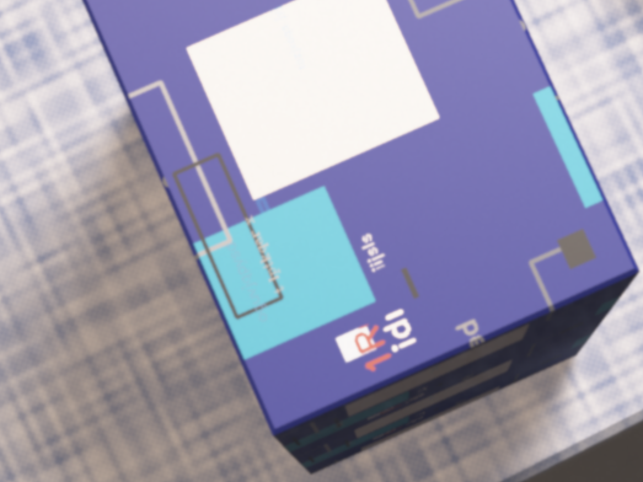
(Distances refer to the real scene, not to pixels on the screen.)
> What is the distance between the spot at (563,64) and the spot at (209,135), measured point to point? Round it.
approximately 0.18 metres
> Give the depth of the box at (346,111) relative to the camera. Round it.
approximately 0.41 metres
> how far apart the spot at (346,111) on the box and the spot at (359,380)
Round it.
approximately 0.04 metres
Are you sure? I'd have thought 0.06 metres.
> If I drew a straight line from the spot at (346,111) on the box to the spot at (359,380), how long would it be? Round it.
approximately 0.04 metres
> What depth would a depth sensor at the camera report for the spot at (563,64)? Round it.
approximately 0.57 metres
